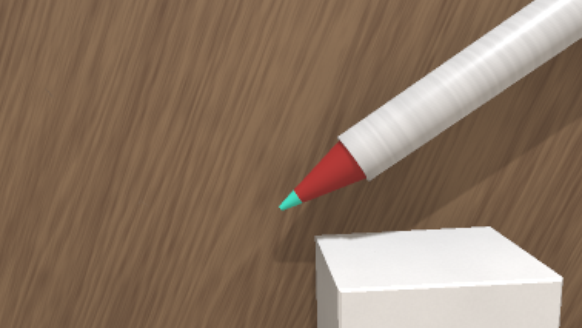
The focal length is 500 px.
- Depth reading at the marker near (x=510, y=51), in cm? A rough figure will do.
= 15
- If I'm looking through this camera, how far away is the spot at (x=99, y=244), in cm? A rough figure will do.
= 17
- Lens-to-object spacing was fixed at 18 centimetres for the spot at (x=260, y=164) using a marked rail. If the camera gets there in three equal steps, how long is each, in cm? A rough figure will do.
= 6
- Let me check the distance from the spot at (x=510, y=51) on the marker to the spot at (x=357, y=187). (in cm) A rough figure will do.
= 7
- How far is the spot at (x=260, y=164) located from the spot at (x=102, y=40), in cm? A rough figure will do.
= 7
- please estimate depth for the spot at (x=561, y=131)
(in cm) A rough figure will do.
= 19
